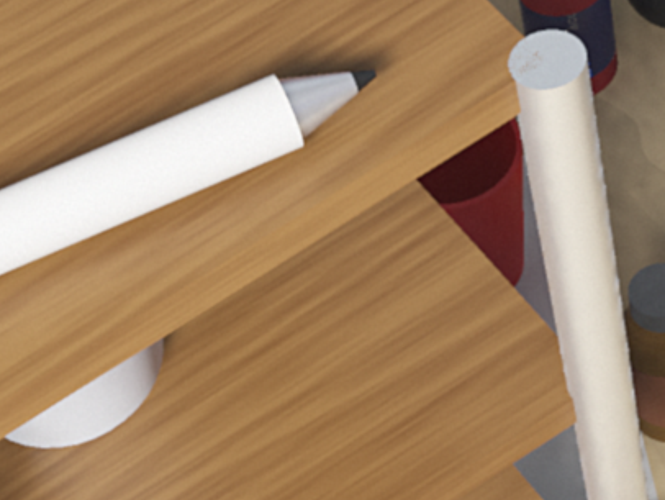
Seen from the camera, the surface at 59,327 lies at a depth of 0.531 m.
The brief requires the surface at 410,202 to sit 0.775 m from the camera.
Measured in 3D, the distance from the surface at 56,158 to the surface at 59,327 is 0.05 m.
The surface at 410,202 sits 0.712 m from the camera.
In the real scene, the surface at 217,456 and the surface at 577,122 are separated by 0.17 m, point to point.
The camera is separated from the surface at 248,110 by 0.536 m.
